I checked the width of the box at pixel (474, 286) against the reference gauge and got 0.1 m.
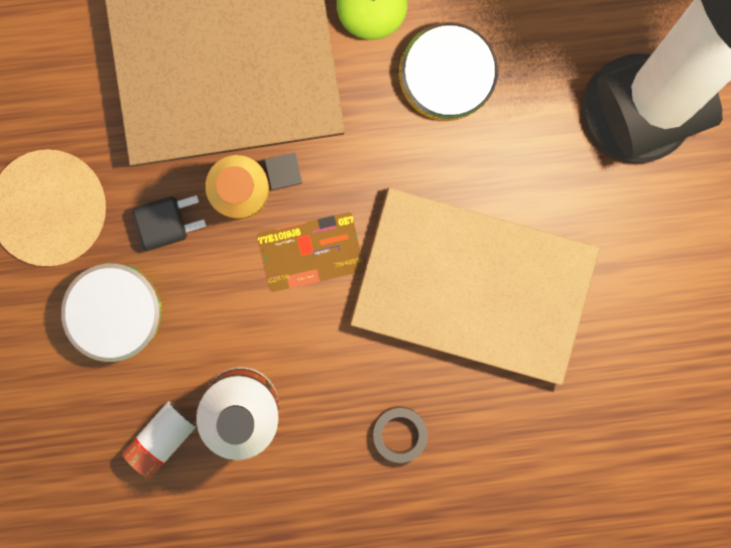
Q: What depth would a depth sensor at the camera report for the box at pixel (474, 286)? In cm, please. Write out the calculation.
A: Real size = 10.0 cm (as stated)
Edges: (455, 354), (494, 218)
Apparent size = sqrt((494 - 455)^2 + (354 - 218)^2) = 141 px
Focal length ≈ 1720 px
Distance from the camera = focal length * real size / apparent size = 1720 * 10.0 / 141 = 122.0 cm
